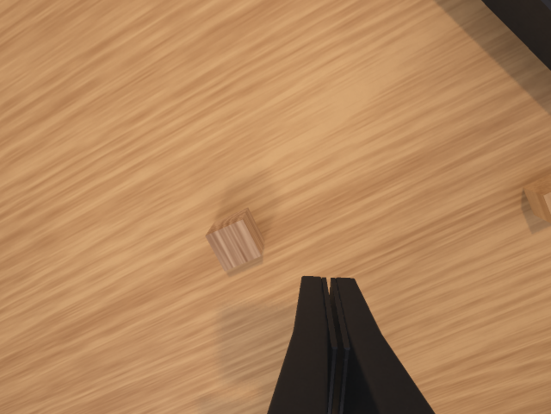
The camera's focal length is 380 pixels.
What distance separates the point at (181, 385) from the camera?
Close to 278 millimetres.

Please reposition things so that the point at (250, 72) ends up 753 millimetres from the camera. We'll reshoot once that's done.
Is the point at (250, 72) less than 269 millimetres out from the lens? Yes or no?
Yes.

